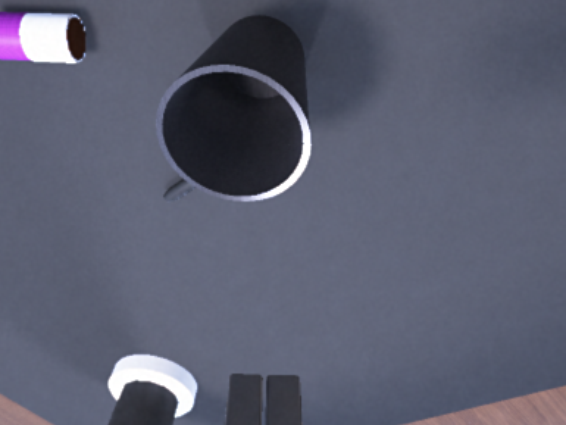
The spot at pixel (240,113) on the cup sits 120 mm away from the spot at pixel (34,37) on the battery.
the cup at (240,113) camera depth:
311 mm
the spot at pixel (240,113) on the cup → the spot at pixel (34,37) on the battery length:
120 mm
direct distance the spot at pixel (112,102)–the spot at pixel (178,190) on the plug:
72 mm
